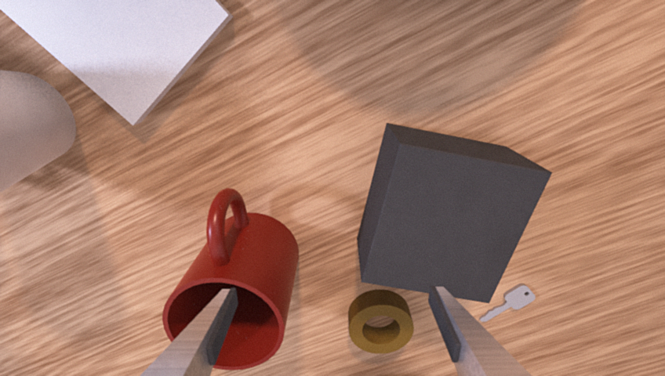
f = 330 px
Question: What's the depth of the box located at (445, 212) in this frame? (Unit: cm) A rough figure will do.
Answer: 19

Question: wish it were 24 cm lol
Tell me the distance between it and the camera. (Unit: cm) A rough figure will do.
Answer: 19

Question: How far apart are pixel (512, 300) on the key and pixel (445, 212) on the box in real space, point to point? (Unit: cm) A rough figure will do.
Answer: 15

